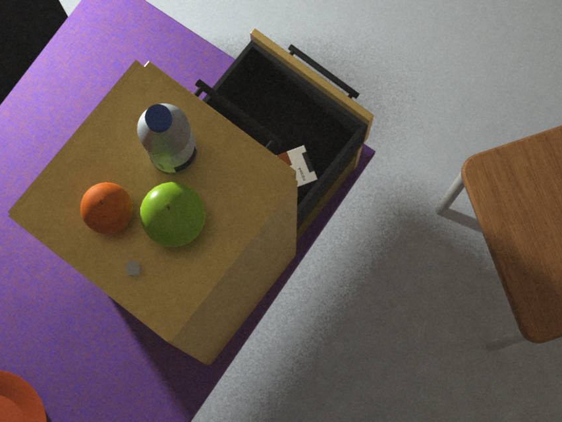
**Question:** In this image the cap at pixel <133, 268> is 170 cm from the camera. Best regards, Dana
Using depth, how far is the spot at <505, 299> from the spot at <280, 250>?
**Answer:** Between the spot at <505, 299> and the spot at <280, 250>, the distance is 162.5 cm.

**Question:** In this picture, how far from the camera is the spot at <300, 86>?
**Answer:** The spot at <300, 86> sits 229.8 cm from the camera.

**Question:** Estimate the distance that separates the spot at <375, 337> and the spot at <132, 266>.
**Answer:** Taking depth into account, the spot at <375, 337> and the spot at <132, 266> are 199 cm apart.

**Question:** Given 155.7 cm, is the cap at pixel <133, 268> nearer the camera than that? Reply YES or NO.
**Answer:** NO

